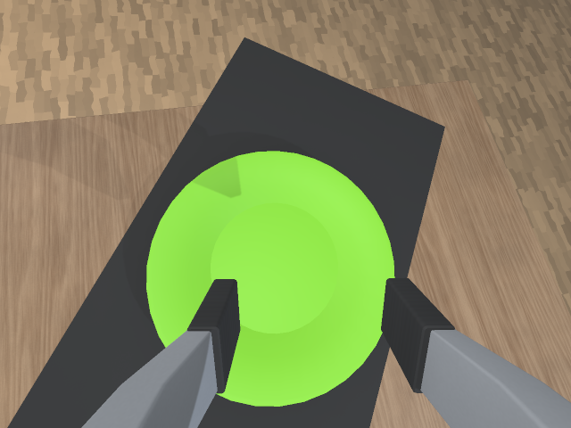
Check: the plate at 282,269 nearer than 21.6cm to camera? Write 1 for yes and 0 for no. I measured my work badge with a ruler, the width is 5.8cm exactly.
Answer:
1
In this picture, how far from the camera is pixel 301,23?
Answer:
Maybe 108.2cm.
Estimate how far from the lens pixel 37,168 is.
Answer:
Pixel 37,168 sits about 17.5cm away.
